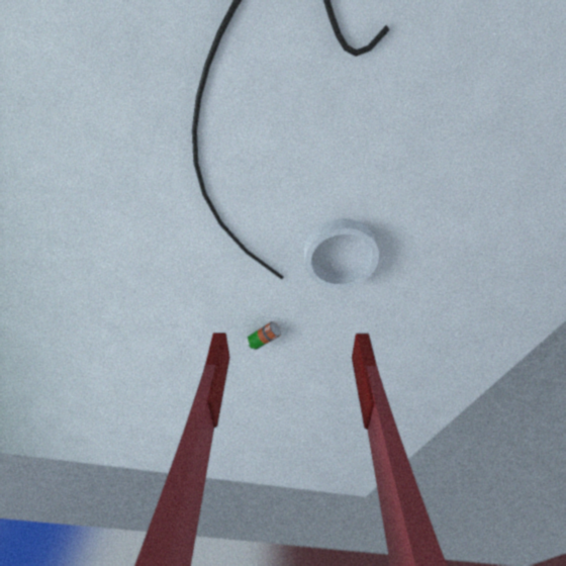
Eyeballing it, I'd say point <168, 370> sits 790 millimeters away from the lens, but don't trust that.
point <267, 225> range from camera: 424 millimeters.
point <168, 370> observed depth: 611 millimeters.
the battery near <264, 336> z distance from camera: 516 millimeters.
